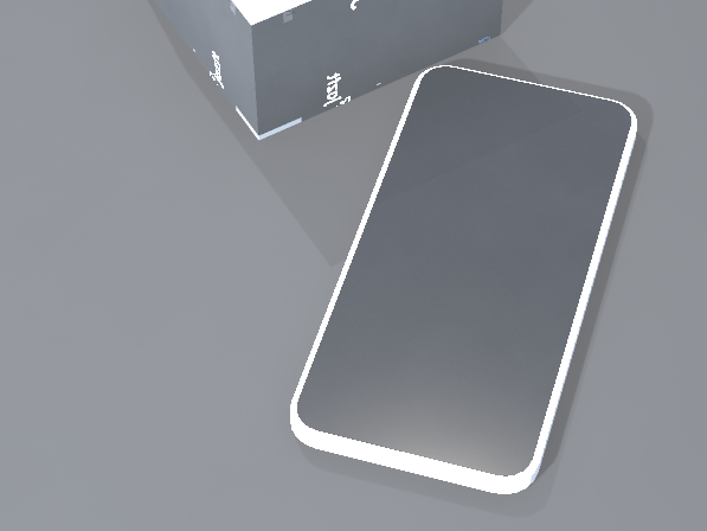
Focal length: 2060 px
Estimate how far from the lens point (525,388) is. Roughly 616 mm.
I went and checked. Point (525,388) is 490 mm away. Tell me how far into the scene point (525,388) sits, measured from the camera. 490 mm.
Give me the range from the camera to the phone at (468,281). Roughly 510 mm.
